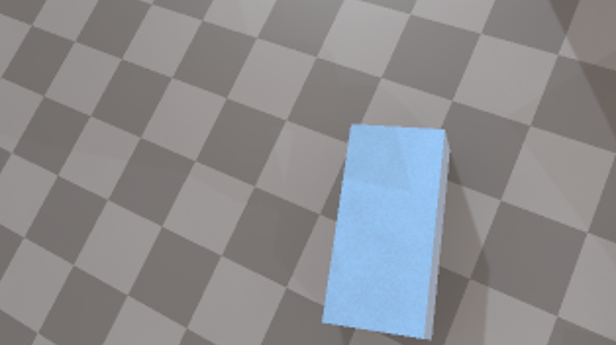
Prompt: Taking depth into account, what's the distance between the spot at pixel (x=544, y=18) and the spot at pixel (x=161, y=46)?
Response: 0.145 m

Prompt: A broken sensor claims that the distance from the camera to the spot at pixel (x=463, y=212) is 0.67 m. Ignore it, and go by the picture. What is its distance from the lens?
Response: 0.195 m

